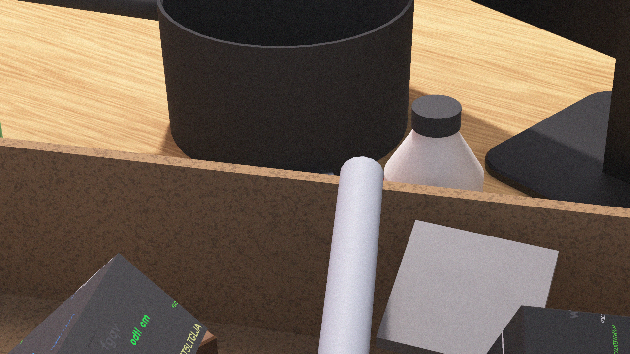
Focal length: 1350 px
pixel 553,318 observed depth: 55.9 cm
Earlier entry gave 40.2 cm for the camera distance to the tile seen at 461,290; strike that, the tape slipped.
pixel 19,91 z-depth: 115.3 cm
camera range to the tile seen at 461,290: 73.1 cm
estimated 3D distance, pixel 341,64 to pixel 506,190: 15.7 cm
